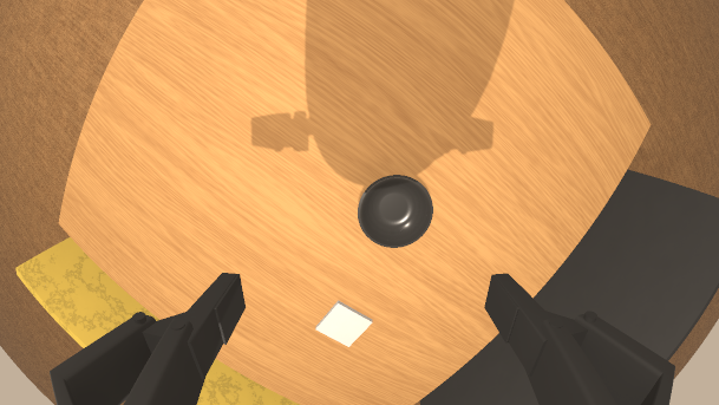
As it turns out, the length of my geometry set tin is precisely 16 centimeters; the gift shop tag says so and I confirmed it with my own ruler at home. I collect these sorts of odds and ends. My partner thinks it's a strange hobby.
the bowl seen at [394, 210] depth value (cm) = 40.6
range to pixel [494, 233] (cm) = 42.3
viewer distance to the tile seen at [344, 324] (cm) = 45
